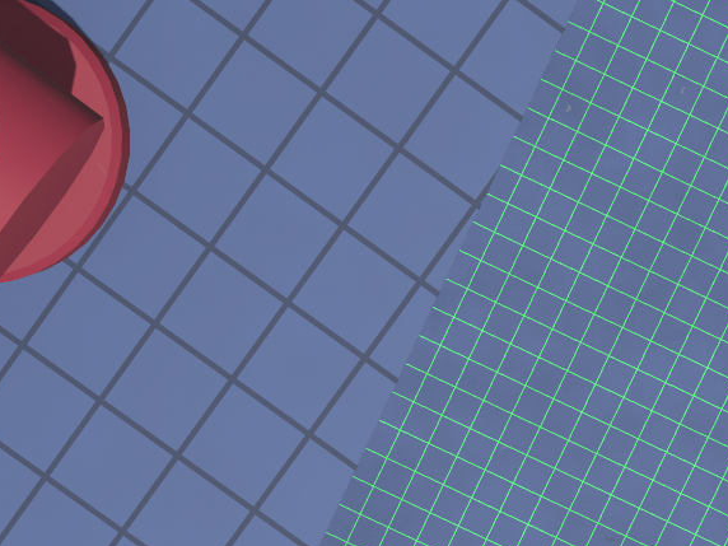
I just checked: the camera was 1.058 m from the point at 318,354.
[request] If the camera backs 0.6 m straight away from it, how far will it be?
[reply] 1.658 m
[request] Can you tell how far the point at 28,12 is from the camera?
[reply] 1.019 m
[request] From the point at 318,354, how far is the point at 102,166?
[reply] 0.131 m
